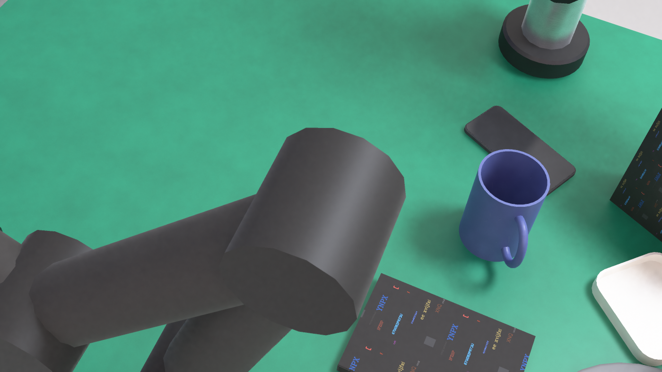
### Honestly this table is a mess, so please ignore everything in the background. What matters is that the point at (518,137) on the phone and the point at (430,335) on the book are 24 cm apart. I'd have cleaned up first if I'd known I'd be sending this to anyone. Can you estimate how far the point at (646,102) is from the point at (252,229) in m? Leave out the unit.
0.643

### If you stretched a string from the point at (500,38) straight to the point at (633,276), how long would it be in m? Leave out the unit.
0.291

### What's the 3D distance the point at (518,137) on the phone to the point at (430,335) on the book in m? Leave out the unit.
0.24

